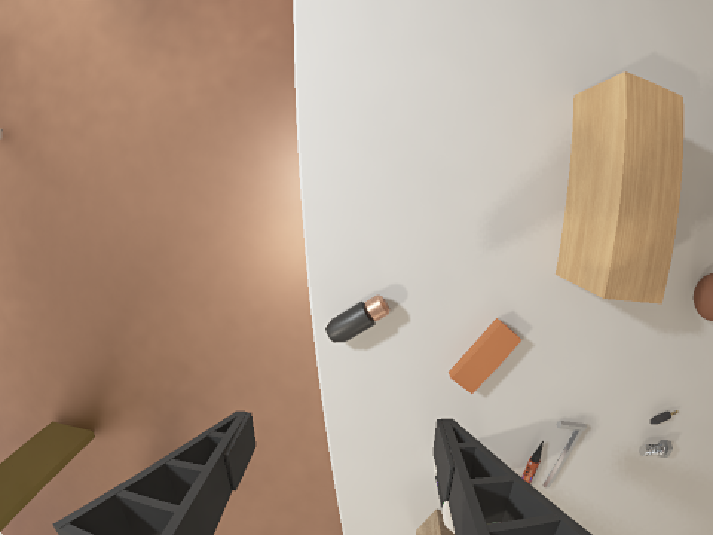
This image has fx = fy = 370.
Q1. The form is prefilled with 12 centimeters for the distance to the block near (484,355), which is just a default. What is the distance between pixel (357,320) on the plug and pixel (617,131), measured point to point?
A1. around 20.4 centimeters

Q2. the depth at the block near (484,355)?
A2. around 25.1 centimeters

